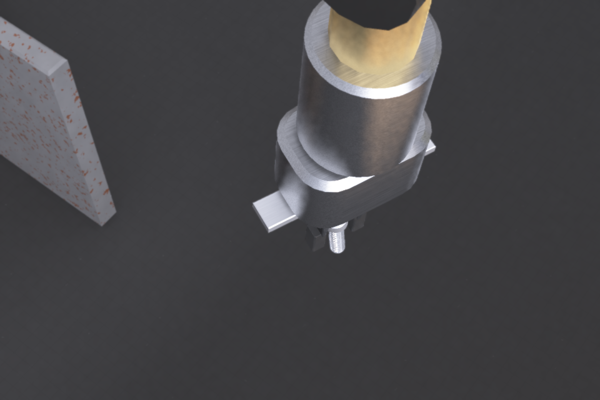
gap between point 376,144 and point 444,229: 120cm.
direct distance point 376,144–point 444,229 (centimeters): 120
